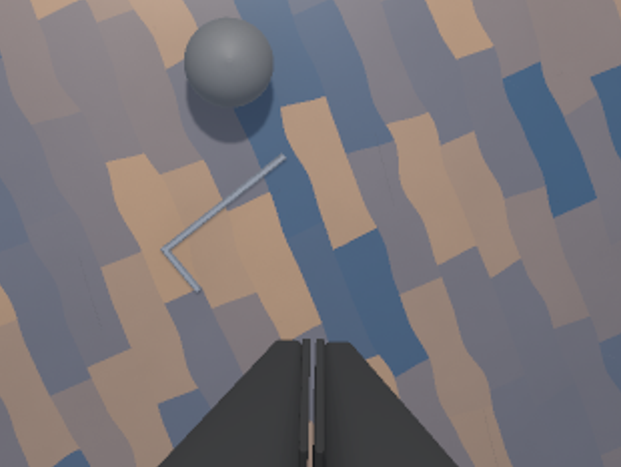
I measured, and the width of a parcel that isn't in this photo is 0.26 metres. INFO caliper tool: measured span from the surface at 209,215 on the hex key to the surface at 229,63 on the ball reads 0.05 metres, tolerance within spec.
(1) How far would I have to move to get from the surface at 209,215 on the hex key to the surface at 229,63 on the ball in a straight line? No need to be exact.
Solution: 0.05 metres.
